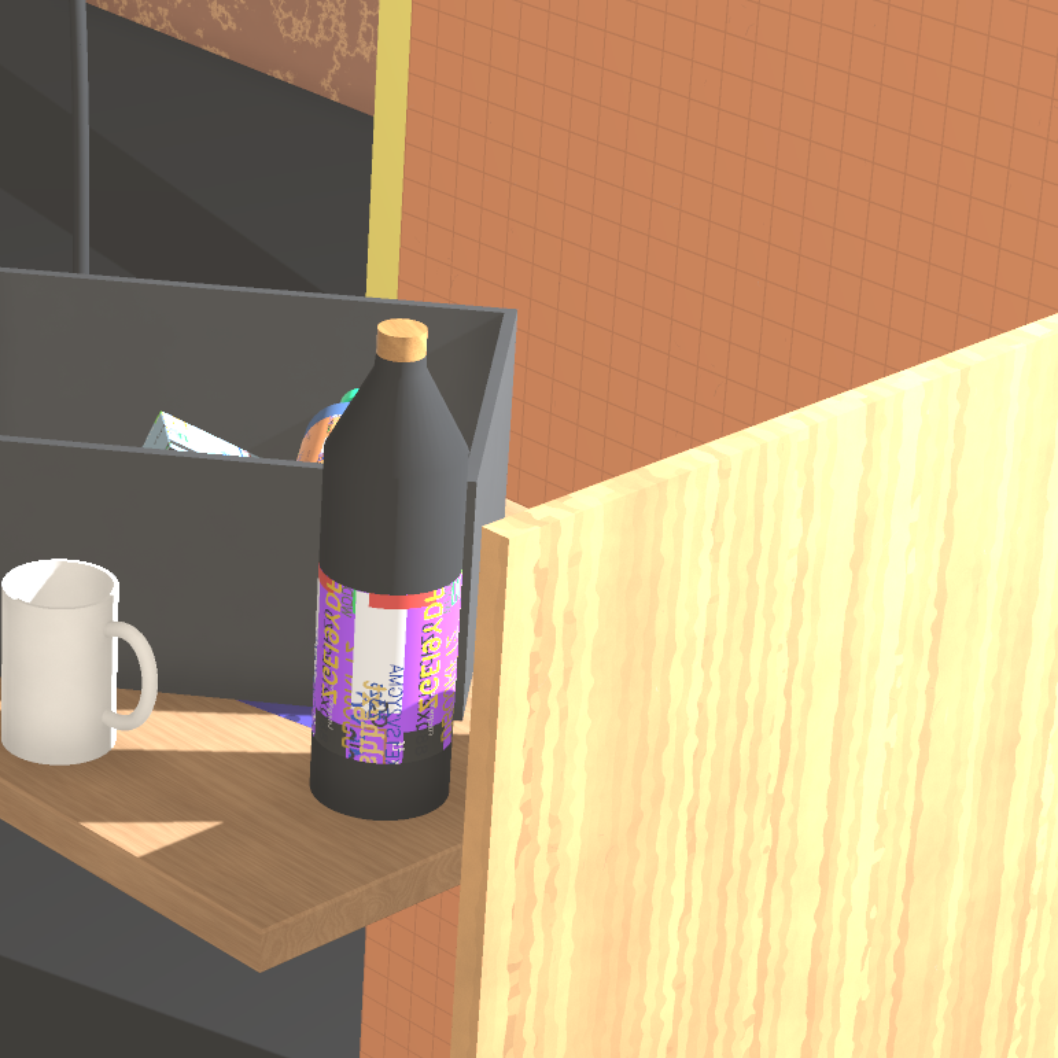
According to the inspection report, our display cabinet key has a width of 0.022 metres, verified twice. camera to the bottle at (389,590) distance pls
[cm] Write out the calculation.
Physical size ≈ 8.7 cm
Edges: (318, 565), (462, 573)
Apparent size = √((462 − 318)² + (573 − 565)²) = 144 px
Focal length ≈ 4160 px
Distance = focal length × physical size ÷ apparent size = 4160 × 8.7 ÷ 144 = 251.3 cm
